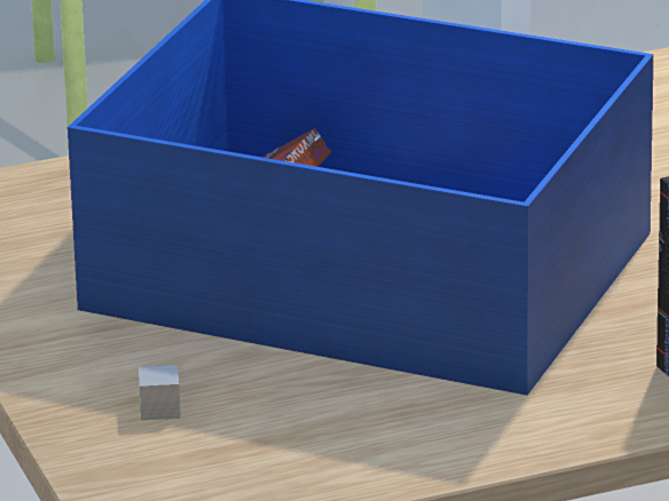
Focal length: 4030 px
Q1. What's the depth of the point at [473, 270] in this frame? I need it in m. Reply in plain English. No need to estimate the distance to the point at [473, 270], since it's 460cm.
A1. The depth of the point at [473, 270] is 4.6m.

